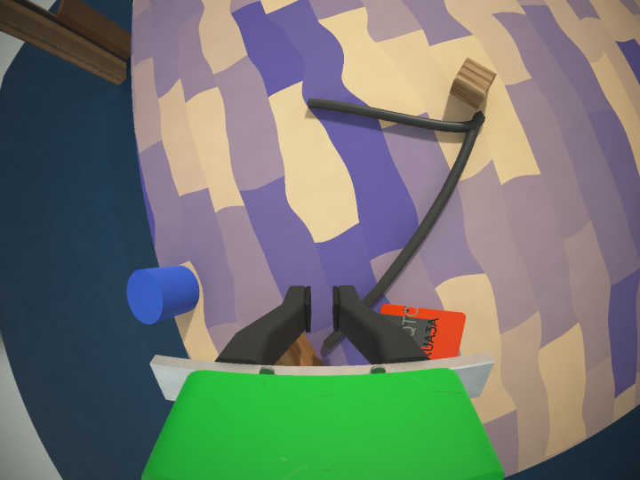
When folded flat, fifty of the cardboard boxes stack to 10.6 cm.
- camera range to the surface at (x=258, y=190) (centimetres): 19.6
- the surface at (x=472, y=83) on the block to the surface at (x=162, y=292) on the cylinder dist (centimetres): 22.9
